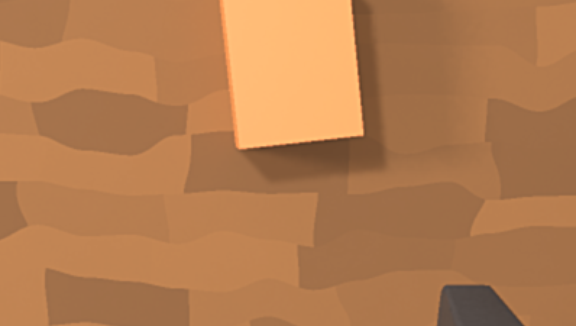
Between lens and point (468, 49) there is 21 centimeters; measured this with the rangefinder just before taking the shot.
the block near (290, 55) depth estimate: 19 centimeters.
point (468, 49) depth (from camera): 21 centimeters.
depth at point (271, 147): 21 centimeters.
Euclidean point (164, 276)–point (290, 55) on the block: 5 centimeters.
